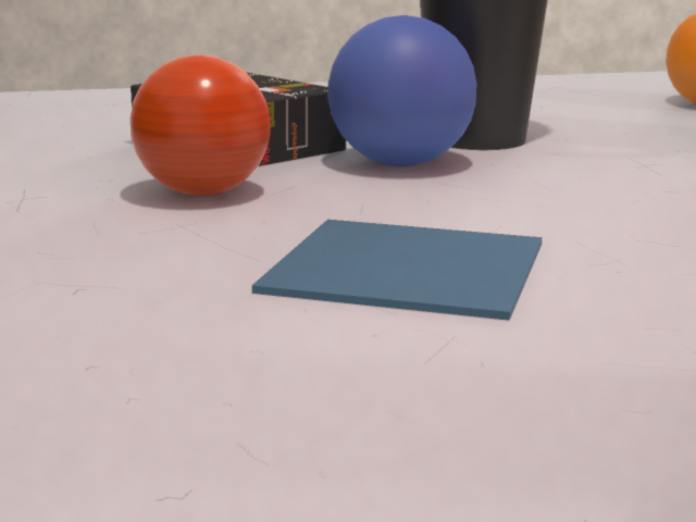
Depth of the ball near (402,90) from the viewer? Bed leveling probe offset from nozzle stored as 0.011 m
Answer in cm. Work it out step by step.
Physical span ≈ 6.5 cm
Opposite edges: (328, 90), (475, 90)
Span in the image = 475 − 328 = 147 px
Focal length ≈ 1110 px
Distance from the camera = focal length × physical span / span in the image = 1110 × 6.5 / 147 = 49.1 cm
